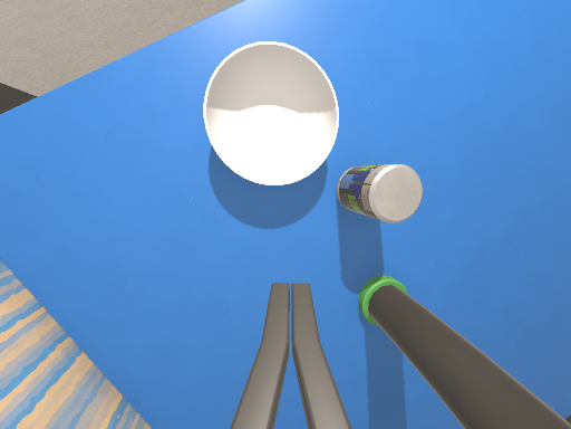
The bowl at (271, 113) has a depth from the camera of 35.8 centimetres.
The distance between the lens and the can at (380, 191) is 29.5 centimetres.
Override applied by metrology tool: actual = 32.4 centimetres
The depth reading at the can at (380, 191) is 32.4 centimetres.
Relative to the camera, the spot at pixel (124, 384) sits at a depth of 42.6 centimetres.
